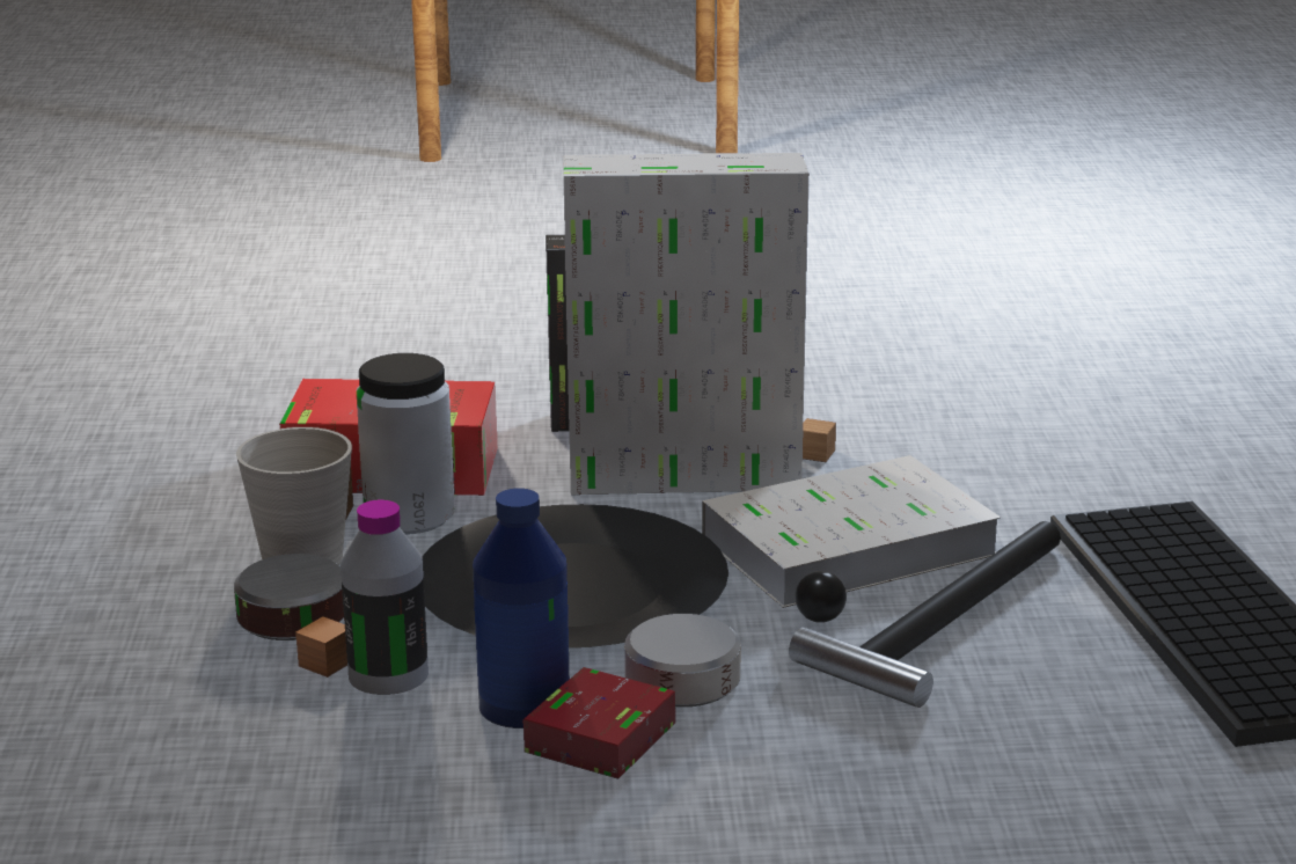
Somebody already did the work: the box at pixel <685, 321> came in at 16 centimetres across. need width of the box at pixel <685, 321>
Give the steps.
Physical span = 16.0 cm (as stated)
No estimate is needed, so the answer is 16.0 cm.
